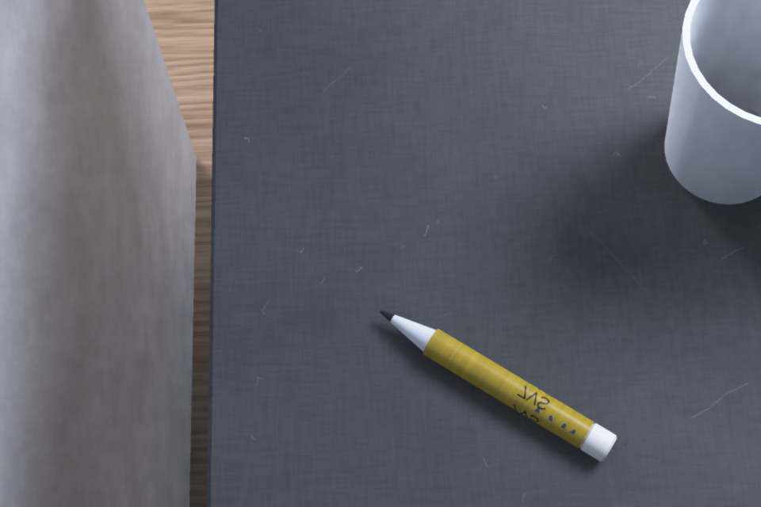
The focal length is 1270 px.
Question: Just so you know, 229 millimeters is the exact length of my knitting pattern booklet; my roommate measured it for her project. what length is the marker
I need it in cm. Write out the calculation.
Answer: Distance ≈ 56.6 cm
Opposite edges: (380, 311), (609, 449)
Apparent size = √((609 − 380)² + (449 − 311)²) = 267 px
Real size = distance × apparent size / focal length = 56.6 × 267 / 1270 = 11.9 cm
